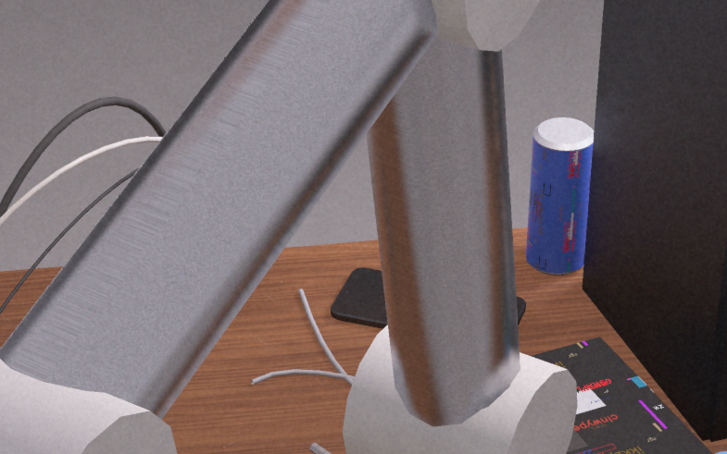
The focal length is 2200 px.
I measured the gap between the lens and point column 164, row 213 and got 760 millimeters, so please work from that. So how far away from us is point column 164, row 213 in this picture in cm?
76 cm
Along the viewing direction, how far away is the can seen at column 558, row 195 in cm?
137.1 cm
